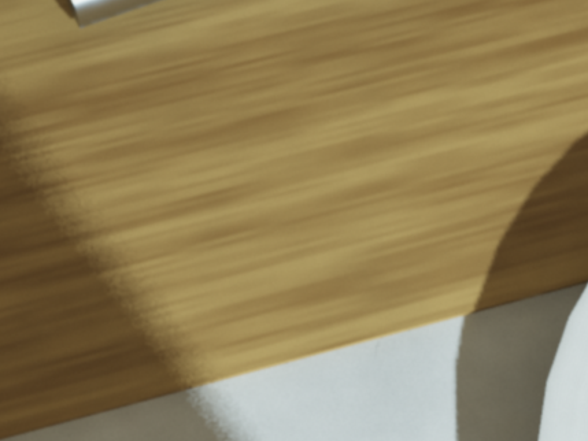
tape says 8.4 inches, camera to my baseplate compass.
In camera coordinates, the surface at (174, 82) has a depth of 19.5 inches.
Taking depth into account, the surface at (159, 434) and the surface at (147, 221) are 2.7 inches apart.
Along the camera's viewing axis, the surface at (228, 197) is 18.8 inches out.
